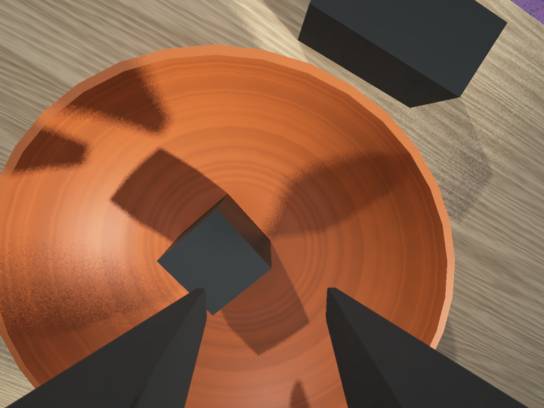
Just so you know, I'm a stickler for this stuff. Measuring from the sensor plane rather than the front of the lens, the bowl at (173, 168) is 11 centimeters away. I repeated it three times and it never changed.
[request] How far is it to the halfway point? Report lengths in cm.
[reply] 5.5
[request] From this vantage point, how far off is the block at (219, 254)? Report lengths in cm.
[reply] 9.4
